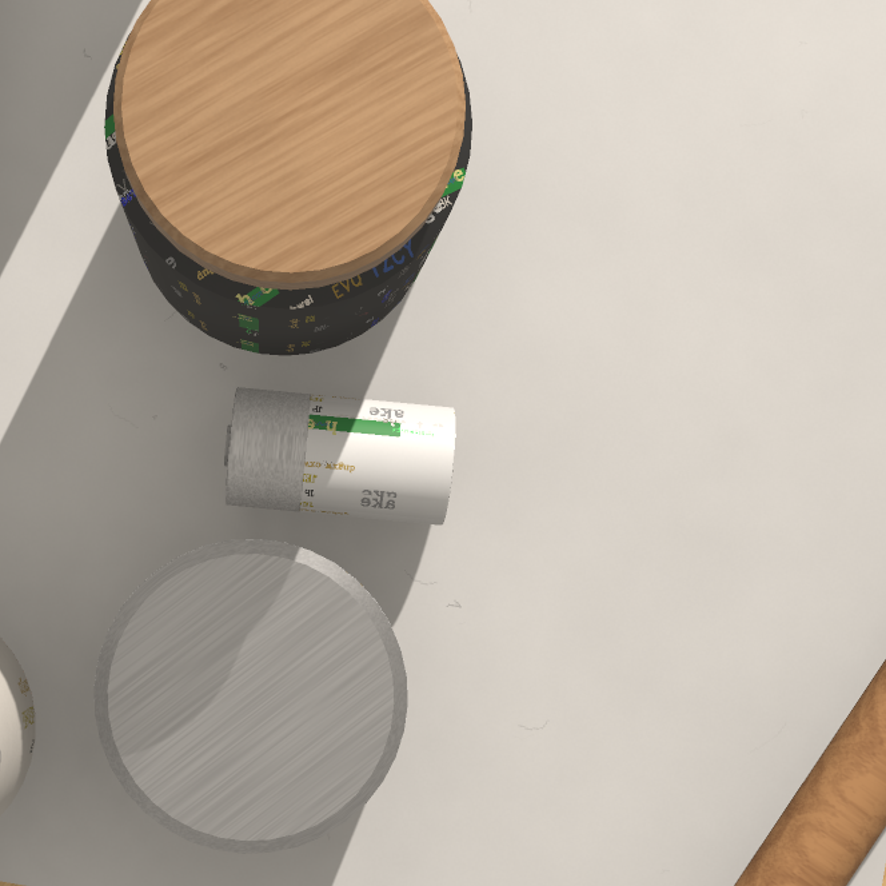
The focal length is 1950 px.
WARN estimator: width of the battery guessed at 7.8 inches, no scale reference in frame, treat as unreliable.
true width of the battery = 1.3 inches
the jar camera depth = 17.2 inches
